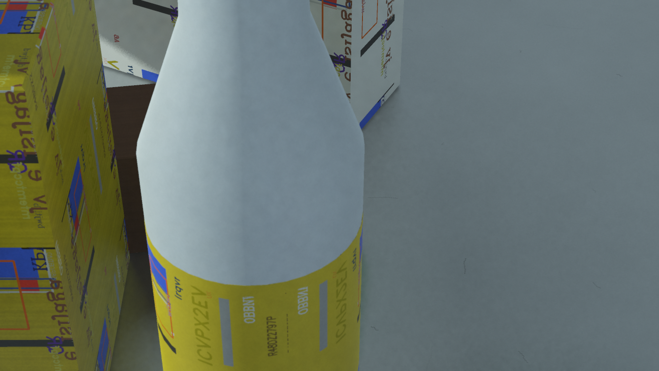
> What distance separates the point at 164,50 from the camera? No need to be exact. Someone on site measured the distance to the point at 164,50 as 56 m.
It looks closer to 56 cm, so I'd double-check that 56 m.
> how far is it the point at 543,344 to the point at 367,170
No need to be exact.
12 cm
